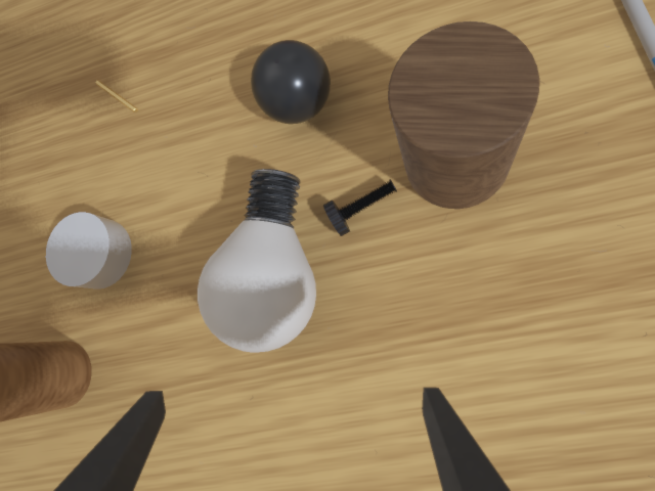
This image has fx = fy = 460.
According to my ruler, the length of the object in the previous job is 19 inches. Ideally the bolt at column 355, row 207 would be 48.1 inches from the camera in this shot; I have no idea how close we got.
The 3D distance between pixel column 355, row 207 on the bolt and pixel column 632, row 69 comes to 6 inches.
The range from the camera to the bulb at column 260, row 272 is 7.9 inches.
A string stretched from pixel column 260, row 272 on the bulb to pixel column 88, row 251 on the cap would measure 5 inches.
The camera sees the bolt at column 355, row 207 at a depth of 9.4 inches.
